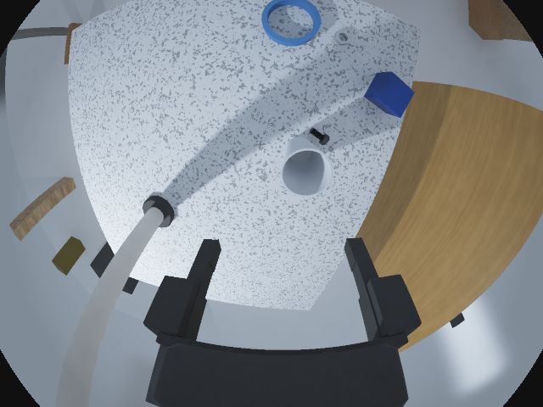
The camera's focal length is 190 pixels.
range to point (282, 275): 22 inches
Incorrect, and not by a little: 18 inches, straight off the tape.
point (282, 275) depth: 18 inches
